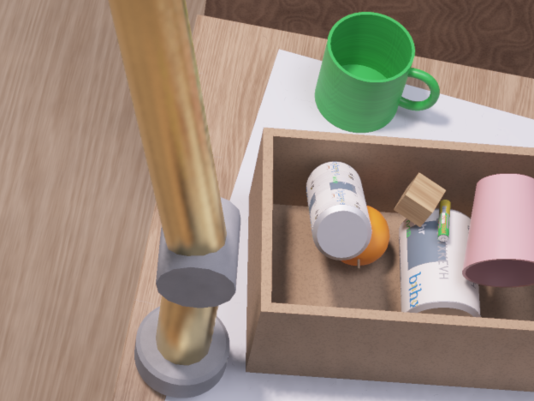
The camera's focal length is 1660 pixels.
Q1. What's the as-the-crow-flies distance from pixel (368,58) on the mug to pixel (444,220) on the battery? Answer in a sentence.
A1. The straight-line distance between pixel (368,58) on the mug and pixel (444,220) on the battery is 26 centimeters.

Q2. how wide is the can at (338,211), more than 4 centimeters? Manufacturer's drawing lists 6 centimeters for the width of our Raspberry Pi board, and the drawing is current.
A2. Yes.

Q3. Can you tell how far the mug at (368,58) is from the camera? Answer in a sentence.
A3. Relative to the camera, the mug at (368,58) sits at a depth of 175 centimeters.

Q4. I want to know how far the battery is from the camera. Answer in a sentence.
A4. In camera coordinates, the battery has a depth of 157 centimeters.

